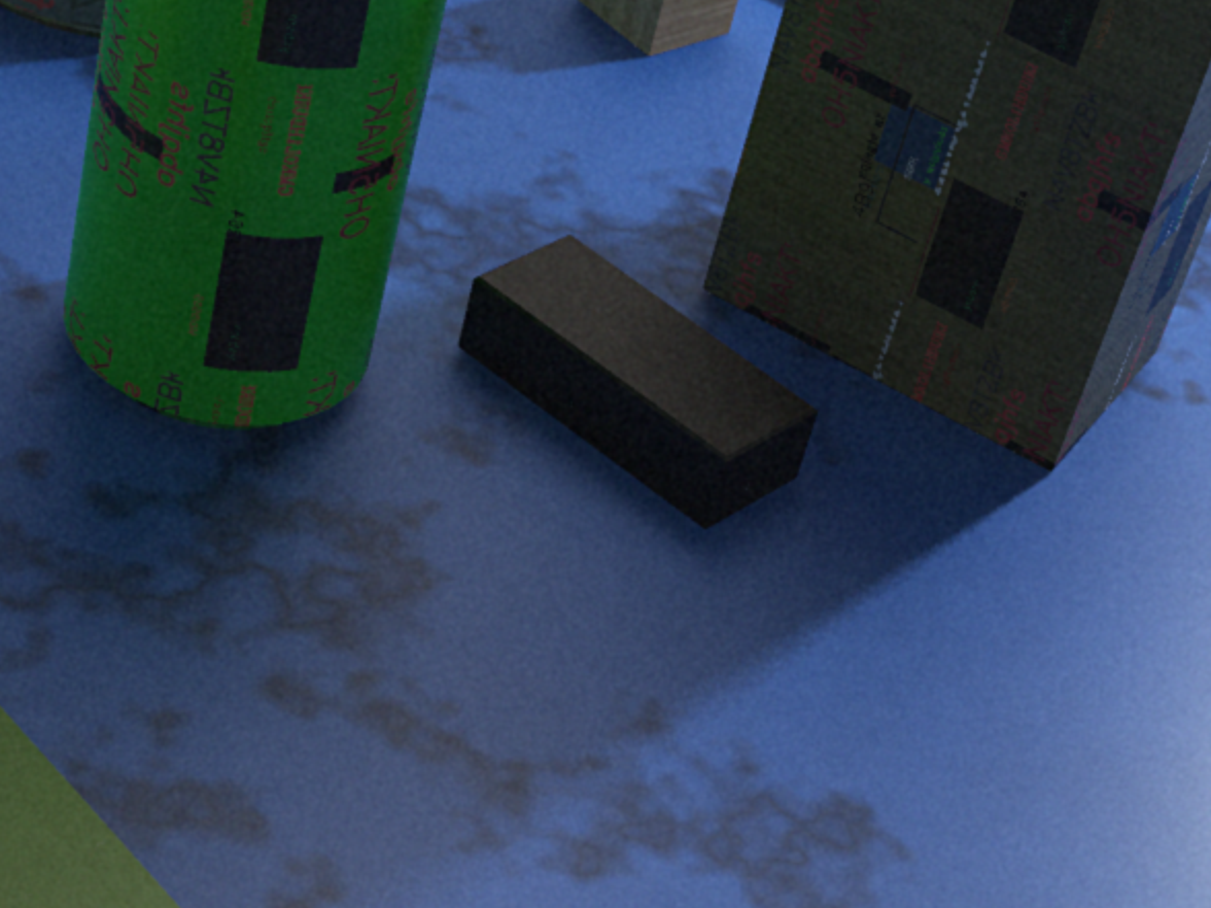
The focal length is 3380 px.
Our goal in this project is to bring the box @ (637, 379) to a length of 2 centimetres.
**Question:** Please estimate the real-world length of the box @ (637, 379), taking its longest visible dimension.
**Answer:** 8 centimetres

